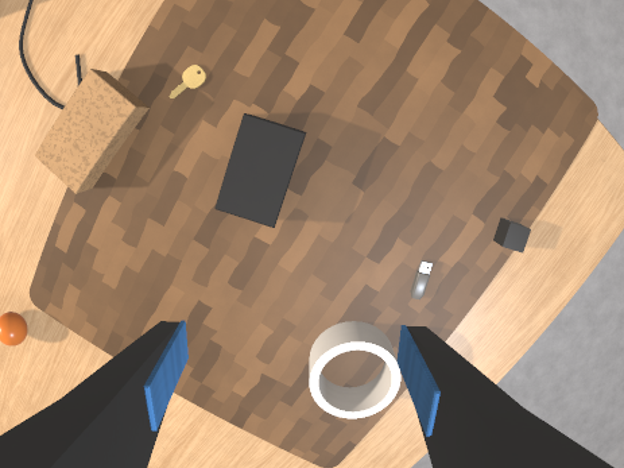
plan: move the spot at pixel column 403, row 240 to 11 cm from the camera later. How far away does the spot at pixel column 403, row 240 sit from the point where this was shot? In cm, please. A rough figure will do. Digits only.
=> 46
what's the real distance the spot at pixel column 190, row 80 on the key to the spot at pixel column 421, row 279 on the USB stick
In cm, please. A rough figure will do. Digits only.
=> 31
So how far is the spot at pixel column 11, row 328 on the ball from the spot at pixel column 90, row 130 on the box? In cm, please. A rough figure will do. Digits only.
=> 26
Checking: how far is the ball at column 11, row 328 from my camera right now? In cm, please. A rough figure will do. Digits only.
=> 44
